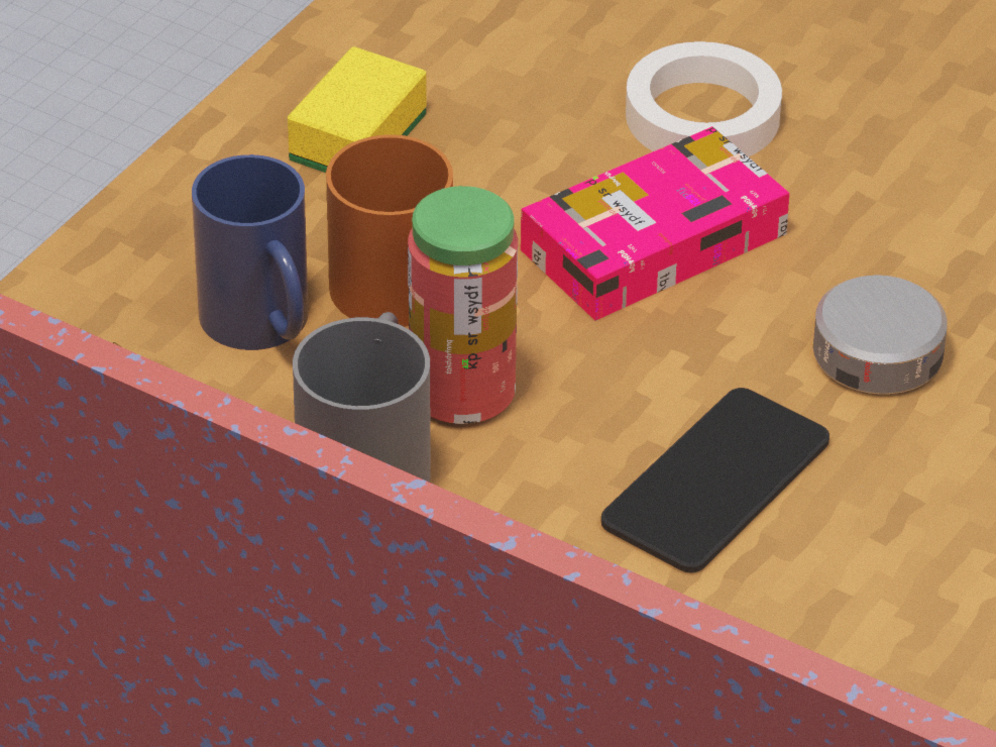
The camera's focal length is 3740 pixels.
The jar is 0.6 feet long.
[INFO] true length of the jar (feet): 0.6
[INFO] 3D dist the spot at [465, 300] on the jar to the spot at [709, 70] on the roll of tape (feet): 1.6
